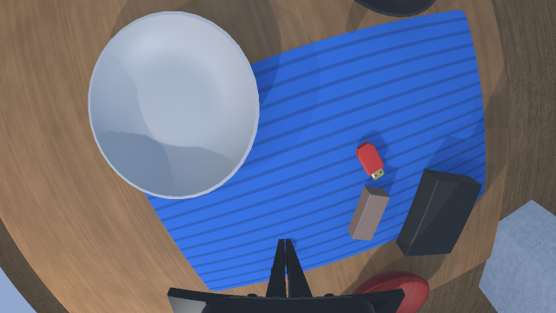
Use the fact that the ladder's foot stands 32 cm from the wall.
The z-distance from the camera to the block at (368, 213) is 25 cm.
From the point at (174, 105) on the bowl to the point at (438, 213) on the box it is 31 cm.
